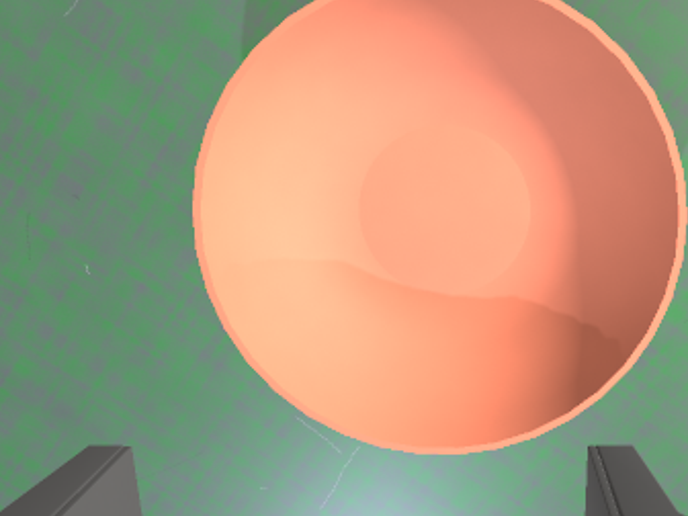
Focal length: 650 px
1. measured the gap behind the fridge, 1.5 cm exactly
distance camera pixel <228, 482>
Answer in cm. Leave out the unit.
35.3
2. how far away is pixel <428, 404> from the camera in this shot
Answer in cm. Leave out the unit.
28.7
